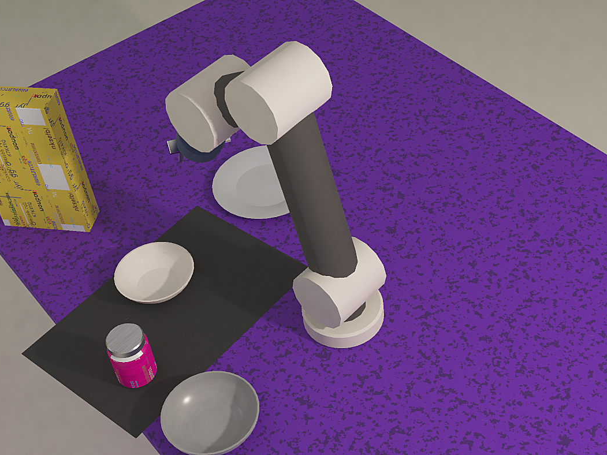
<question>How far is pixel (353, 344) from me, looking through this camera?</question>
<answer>5.3 ft</answer>
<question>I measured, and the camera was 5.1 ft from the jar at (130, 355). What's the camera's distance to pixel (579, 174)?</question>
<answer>6.1 ft</answer>
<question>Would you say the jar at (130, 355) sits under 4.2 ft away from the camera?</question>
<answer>No</answer>
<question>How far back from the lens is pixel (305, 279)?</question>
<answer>5.1 ft</answer>
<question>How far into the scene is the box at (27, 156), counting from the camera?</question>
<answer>5.8 ft</answer>
